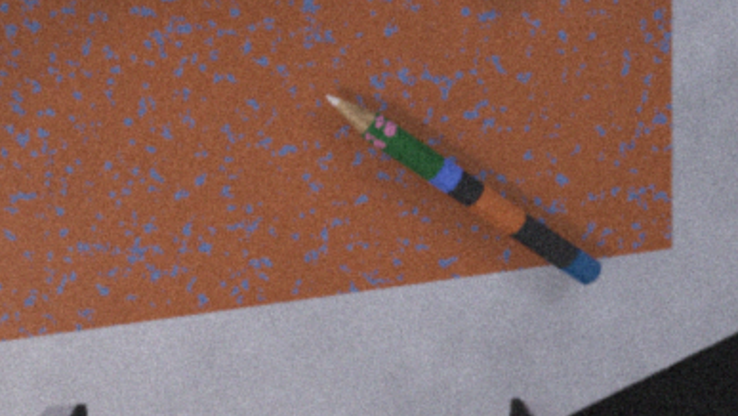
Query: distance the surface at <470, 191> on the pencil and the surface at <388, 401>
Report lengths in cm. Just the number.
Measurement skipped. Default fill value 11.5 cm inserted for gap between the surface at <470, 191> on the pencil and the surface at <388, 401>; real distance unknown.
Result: 9.4
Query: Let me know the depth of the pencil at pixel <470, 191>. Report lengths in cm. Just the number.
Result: 25.4
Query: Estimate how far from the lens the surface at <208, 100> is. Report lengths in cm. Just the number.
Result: 24.2
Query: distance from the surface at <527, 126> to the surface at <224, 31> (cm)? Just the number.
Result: 11.8
